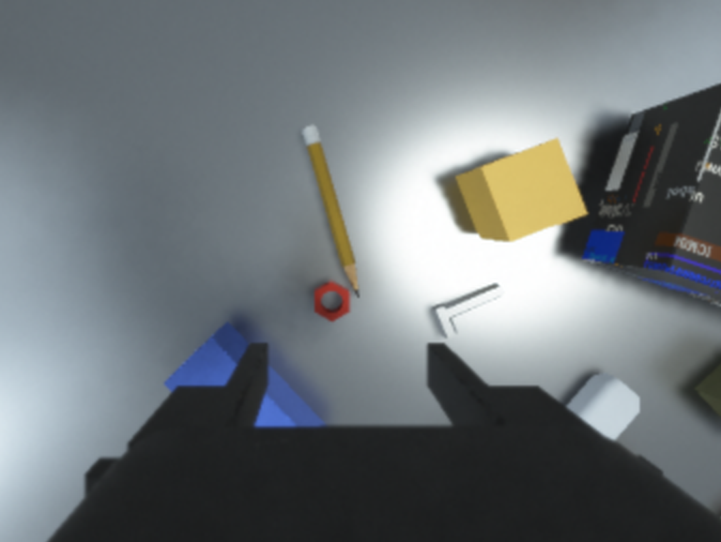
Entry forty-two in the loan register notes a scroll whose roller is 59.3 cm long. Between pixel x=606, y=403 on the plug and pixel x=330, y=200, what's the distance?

Roughly 18.5 cm in a straight line.

